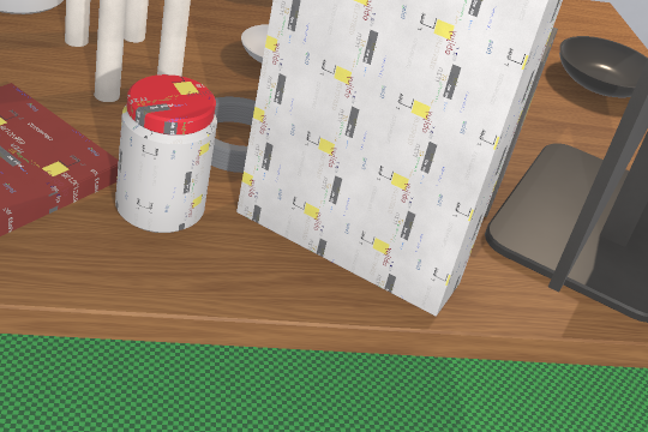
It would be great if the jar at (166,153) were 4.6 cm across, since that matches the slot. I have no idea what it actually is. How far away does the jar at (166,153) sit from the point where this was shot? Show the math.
Actual size ~ 7.2 cm
Endpoints: (120, 148), (211, 159)
Size in pixels = sqrt((211 - 120)**2 + (159 - 148)**2) = 92 px
Focal length ~ 930 px
Depth = focal length * actual size / size in pixels = 930 * 7.2 / 92 = 72.8 cm
